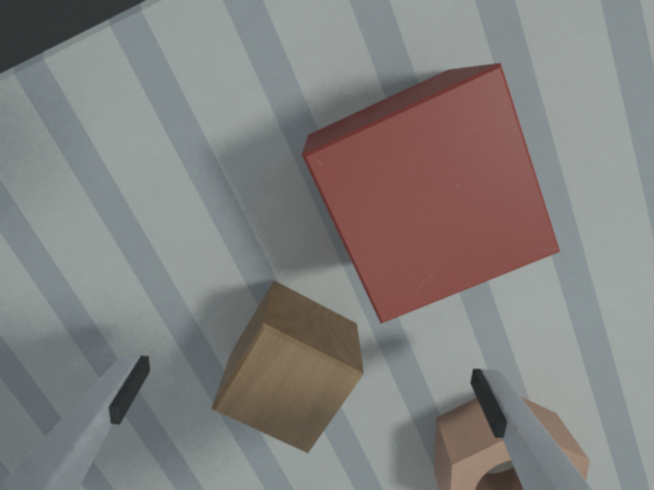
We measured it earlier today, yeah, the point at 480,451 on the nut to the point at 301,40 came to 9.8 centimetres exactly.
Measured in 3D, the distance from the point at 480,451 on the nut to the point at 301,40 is 9.8 centimetres.
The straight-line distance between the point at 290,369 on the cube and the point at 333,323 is 1.8 centimetres.
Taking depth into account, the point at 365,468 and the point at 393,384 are 2.8 centimetres apart.
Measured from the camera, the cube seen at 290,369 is 9.5 centimetres away.
